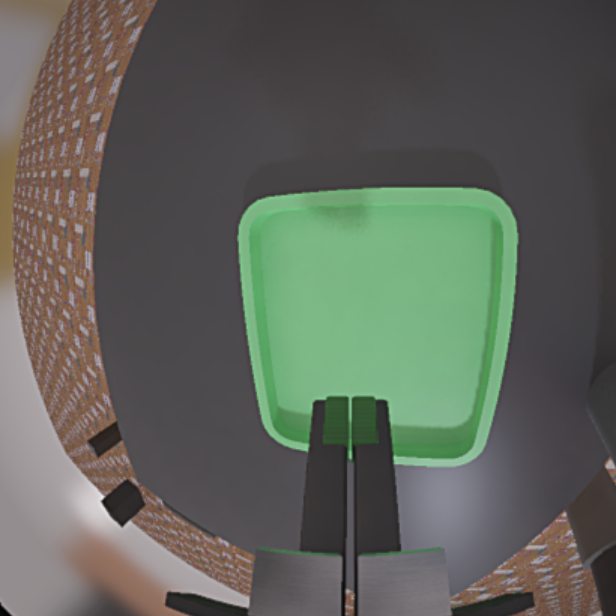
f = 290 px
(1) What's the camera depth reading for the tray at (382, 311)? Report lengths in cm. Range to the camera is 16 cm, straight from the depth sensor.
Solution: You said it's 16 cm.
